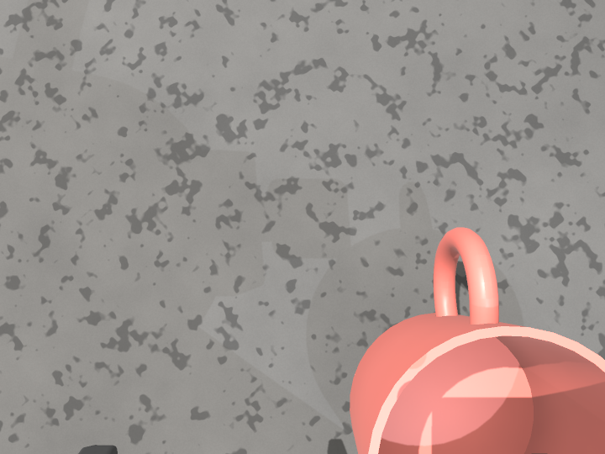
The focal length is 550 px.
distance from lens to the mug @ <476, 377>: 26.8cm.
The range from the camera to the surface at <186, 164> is 28.9cm.
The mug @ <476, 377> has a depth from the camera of 26.8cm.
